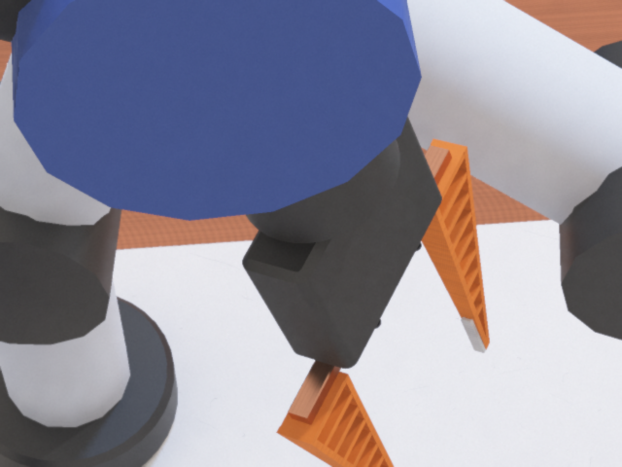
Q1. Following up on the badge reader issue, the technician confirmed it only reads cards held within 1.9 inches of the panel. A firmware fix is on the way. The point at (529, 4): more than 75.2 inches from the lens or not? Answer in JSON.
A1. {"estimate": false}

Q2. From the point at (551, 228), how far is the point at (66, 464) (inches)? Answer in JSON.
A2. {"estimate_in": 13.6}

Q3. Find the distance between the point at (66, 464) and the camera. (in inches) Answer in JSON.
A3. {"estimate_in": 41.8}

